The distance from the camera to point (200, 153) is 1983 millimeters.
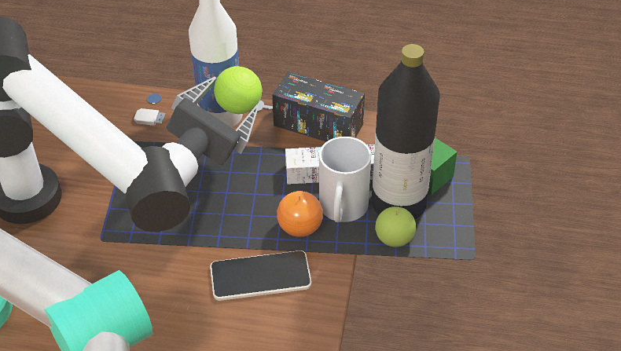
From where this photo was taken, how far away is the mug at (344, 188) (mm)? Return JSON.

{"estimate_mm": 2047}

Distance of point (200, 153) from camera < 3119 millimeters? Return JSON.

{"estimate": true}

